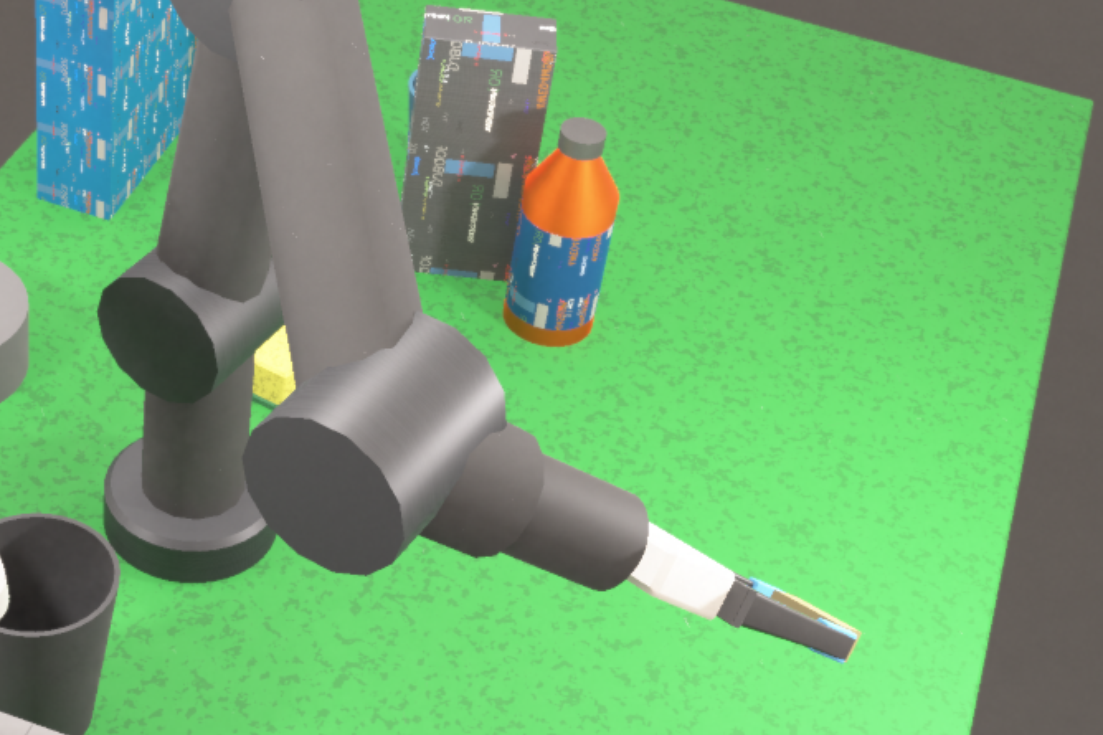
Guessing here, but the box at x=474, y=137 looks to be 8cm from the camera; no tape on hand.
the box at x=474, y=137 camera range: 144cm
